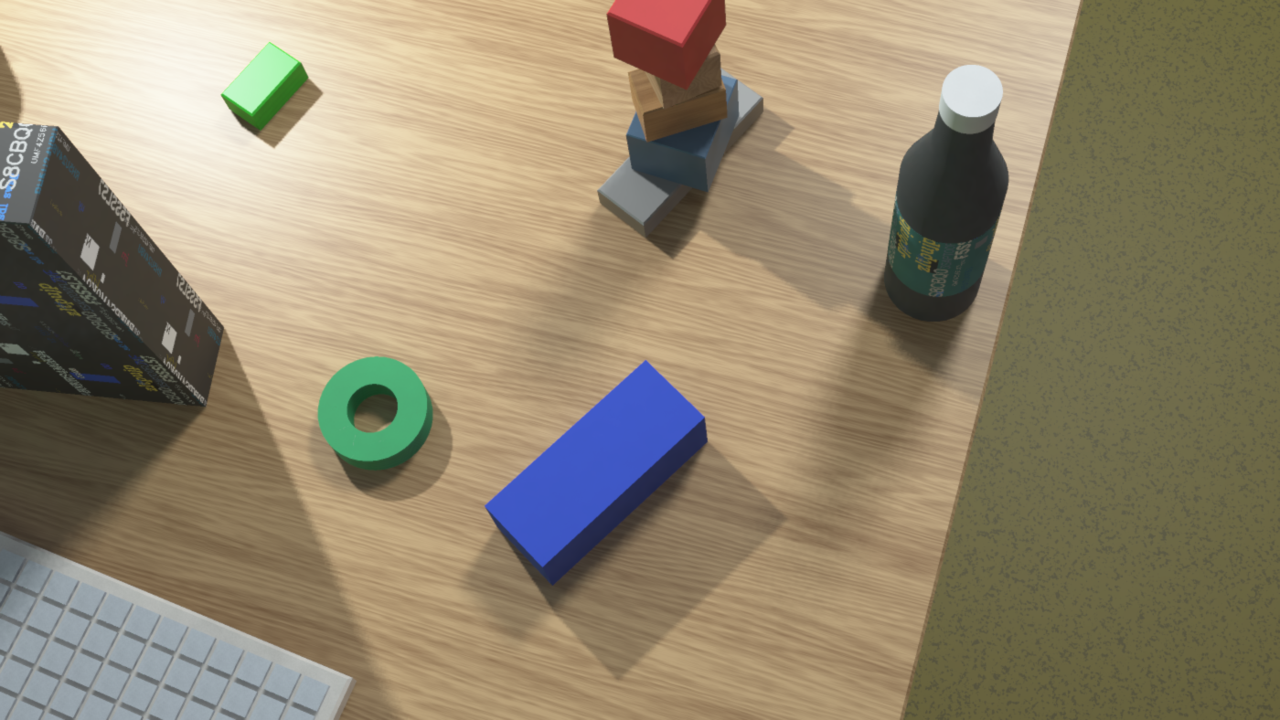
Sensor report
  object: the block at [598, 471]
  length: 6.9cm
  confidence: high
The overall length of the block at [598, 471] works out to 6.9cm.
